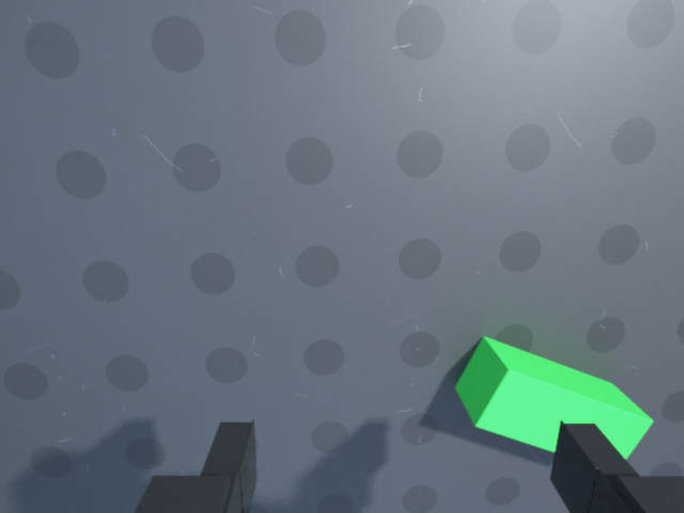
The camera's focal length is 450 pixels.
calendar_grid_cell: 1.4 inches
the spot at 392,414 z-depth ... 9.4 inches
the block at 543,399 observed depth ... 8.1 inches
